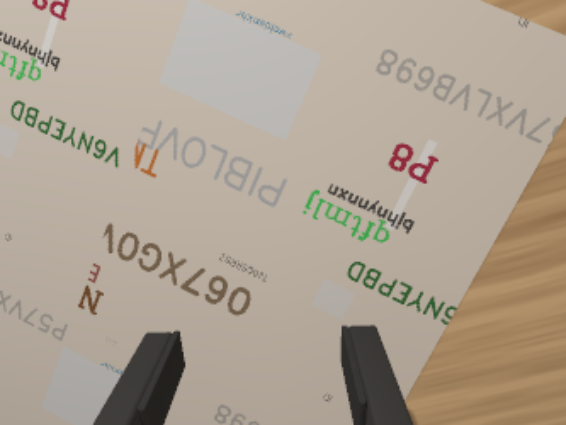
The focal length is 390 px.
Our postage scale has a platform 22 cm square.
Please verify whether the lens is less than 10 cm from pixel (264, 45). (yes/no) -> No.
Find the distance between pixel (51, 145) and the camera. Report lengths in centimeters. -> About 14.5 cm.
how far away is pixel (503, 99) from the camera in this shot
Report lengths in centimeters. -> About 12.1 cm.
